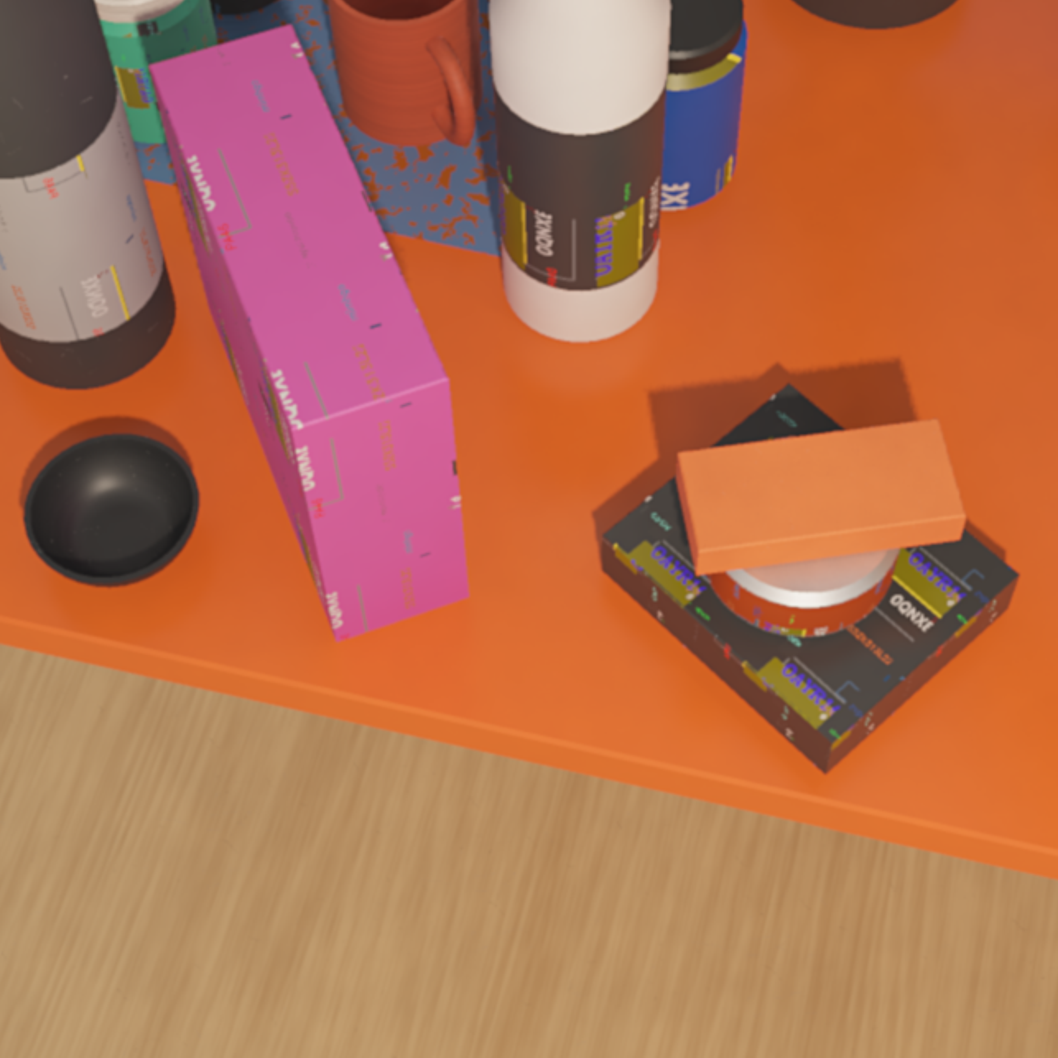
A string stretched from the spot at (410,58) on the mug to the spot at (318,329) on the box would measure 0.27 m.
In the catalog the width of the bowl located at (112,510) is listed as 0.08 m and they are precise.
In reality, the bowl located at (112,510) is 0.08 m wide.
